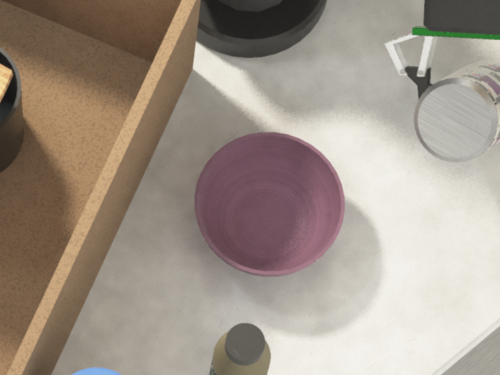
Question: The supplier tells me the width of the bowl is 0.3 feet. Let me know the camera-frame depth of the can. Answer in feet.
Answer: 5 feet

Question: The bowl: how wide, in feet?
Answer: 0.3 feet

